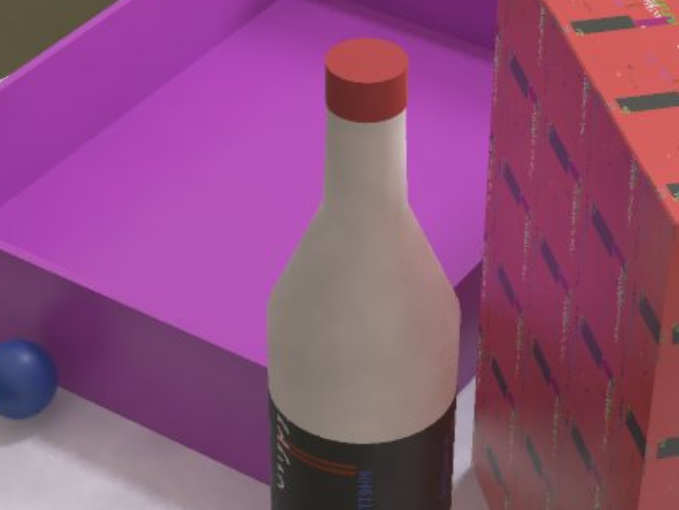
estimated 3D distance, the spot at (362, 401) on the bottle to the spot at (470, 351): 0.26 m
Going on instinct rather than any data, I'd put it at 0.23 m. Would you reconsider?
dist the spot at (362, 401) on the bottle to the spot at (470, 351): 0.26 m
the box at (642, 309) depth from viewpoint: 0.75 m
